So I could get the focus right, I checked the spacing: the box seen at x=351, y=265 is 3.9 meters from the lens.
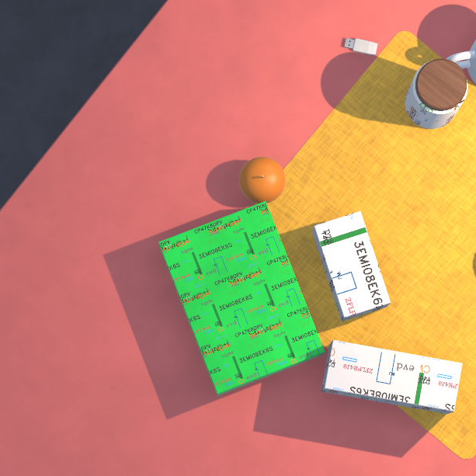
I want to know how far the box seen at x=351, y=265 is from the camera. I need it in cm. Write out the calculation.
Distance = 390.0 cm, as given
Answer: 390.0 cm
